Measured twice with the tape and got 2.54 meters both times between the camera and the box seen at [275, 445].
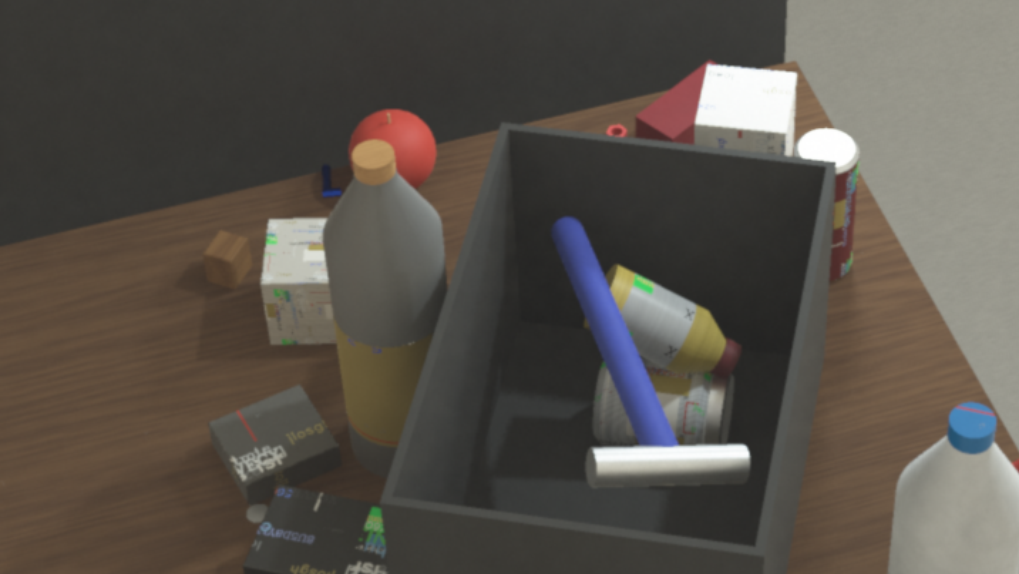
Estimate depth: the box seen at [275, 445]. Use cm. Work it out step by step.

Distance from the camera ≈ 254.0 cm (your figure)
So the depth is 254.0 cm.
